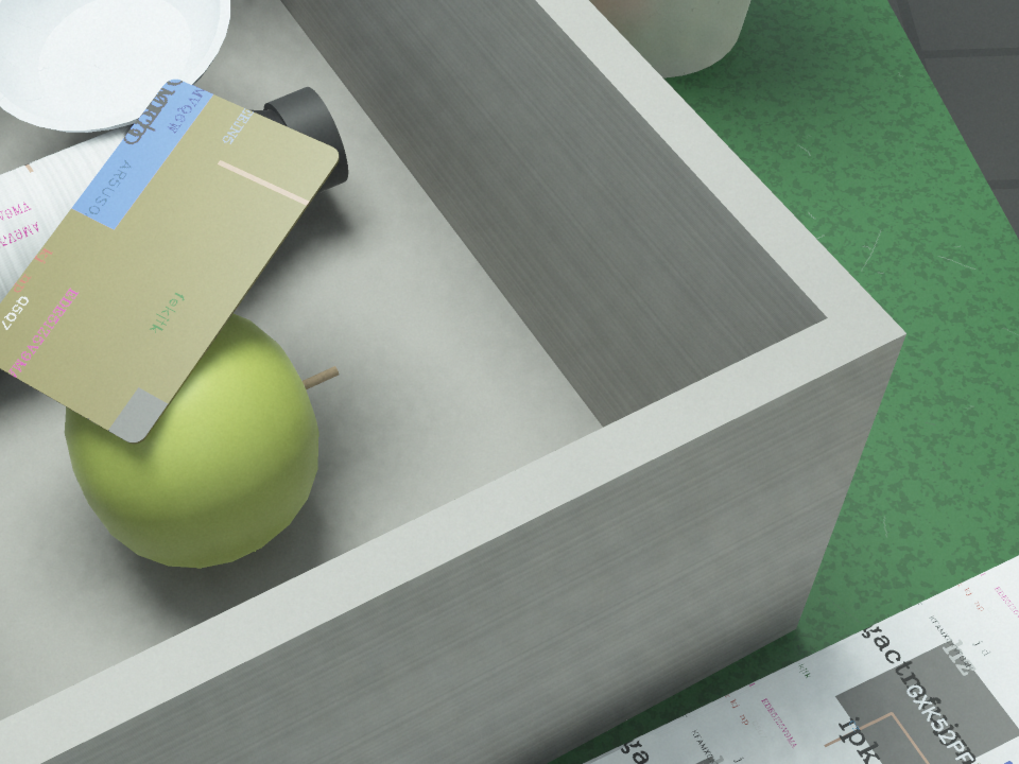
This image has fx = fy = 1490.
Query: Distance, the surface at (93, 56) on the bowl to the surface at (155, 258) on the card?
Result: ~11.3 centimetres
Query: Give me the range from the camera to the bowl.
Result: The depth is 44 centimetres.
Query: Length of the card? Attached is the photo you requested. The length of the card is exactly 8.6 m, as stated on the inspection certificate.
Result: 8.6 m can't be right. It looks like about 8.6 centimetres.
